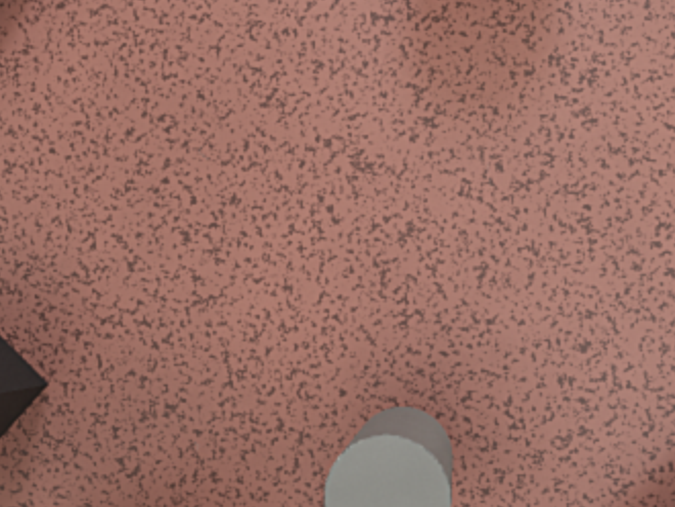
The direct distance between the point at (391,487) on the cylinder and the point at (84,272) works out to 4.3 in.
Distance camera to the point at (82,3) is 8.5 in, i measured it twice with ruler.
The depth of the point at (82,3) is 8.5 in.
